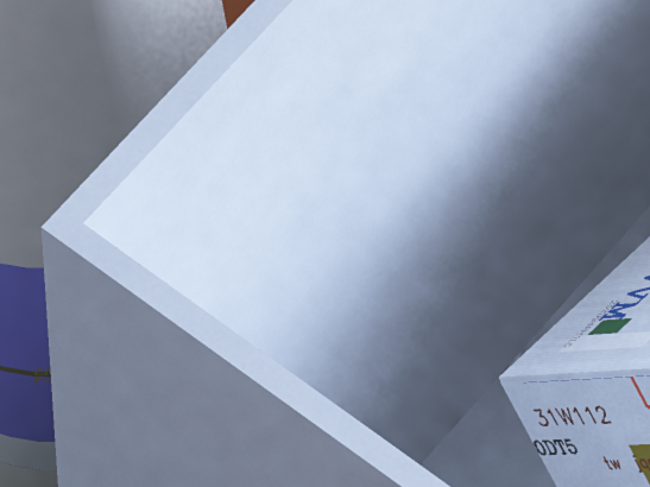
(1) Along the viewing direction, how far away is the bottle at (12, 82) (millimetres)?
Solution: 923
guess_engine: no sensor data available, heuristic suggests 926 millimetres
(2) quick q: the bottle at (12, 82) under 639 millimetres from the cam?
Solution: nope
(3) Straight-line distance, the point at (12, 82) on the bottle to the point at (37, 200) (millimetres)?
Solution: 25
